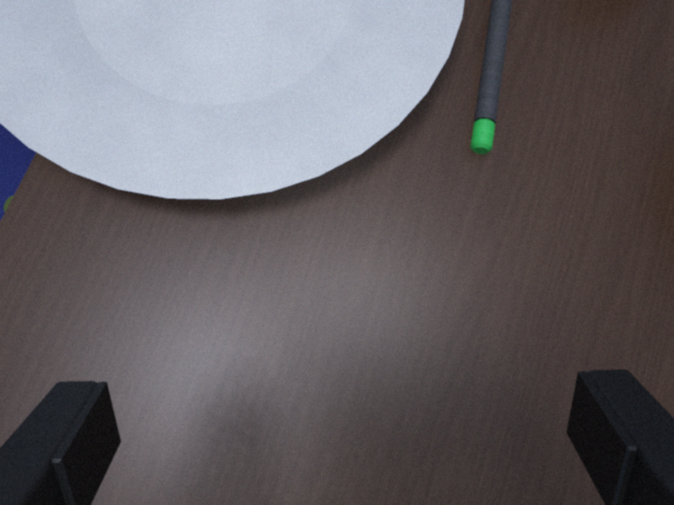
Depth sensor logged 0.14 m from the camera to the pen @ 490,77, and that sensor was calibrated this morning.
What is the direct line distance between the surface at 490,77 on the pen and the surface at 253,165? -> It comes to 0.064 m.
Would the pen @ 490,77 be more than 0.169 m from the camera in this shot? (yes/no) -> no
